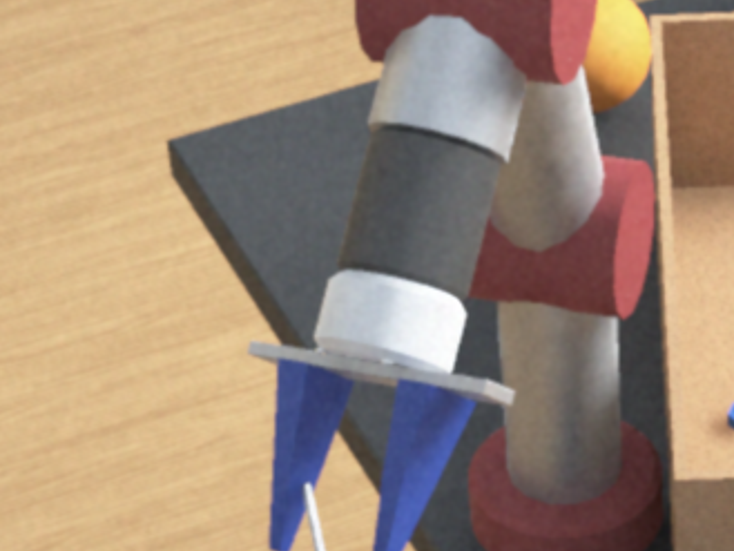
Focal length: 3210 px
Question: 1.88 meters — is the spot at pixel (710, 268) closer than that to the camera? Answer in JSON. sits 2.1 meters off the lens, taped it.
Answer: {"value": false}

